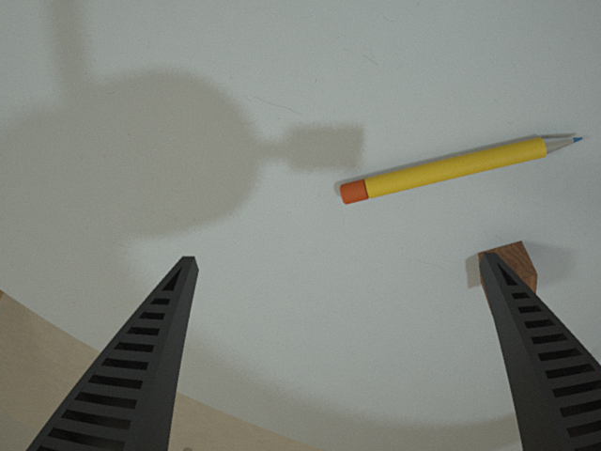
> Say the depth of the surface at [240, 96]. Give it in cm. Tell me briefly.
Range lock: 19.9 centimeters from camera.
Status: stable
19.9 centimeters.
